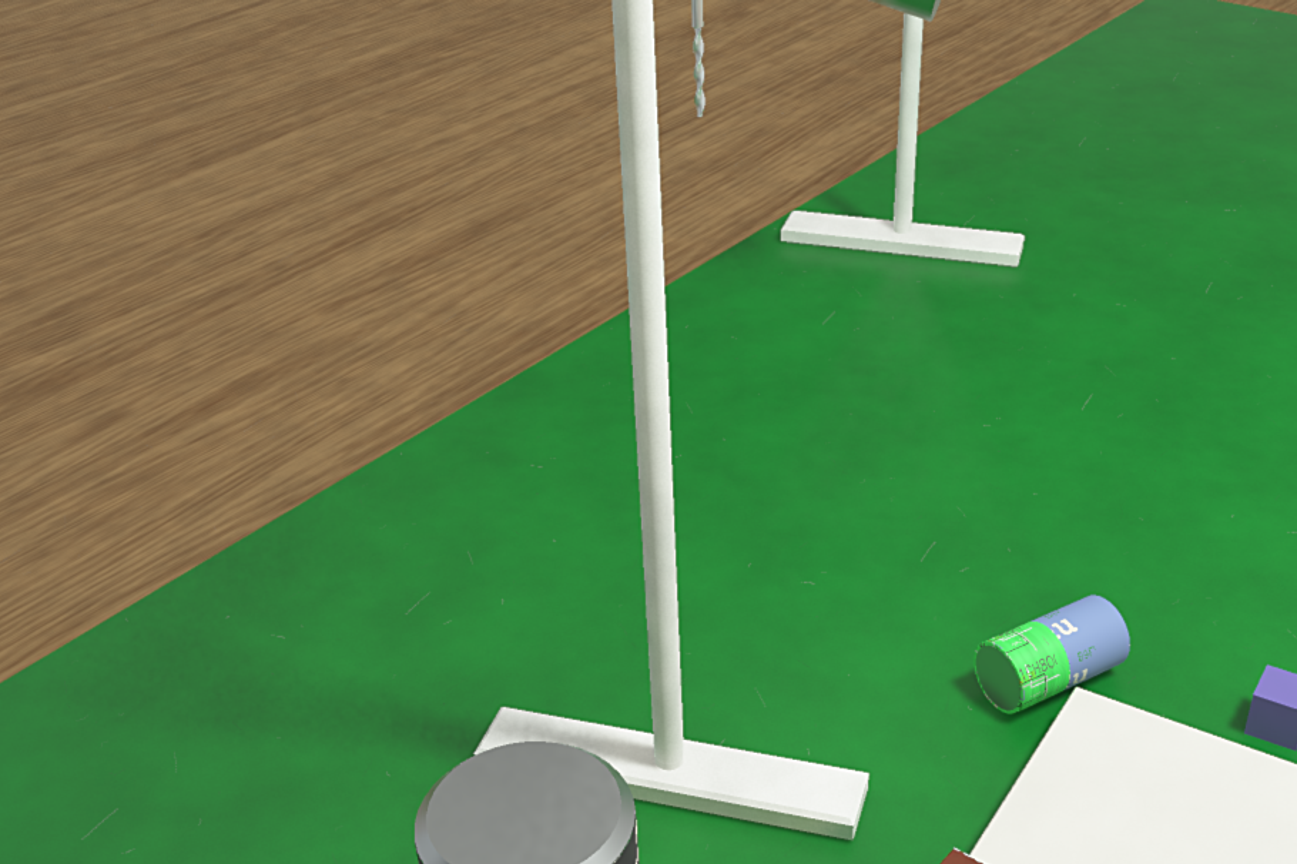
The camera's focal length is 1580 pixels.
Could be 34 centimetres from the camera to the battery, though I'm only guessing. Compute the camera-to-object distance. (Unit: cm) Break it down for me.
Actual span ≈ 6.8 cm
Opposite edges: (981, 685), (1122, 620)
Span in the image = √((1122 - 981)² + (685 - 620)²) = 155 px
Depth = focal length × actual span / span in the image = 1580 × 6.8 / 155 = 69.3 cm
